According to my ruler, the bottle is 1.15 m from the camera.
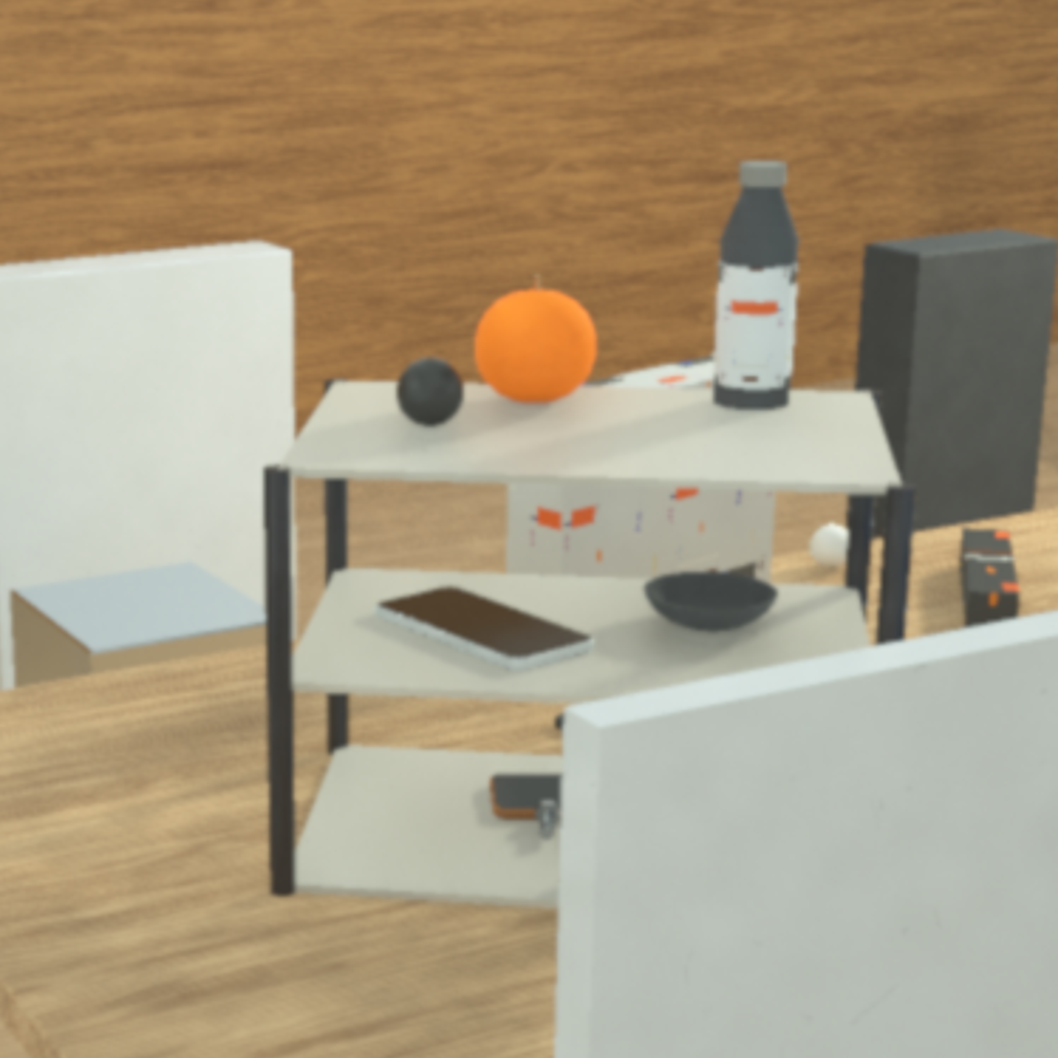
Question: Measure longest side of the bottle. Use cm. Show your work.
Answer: Depth = 115.0 cm, as given
Opposite edges: (750, 409), (763, 163)
Size in pixels = √((763 - 750)² + (409 - 163)²) = 246 px
Focal length ≈ 2280 px
Physical size = depth · size in pixels / focal length = 115.0 · 246 / 2280 = 12.4 cm
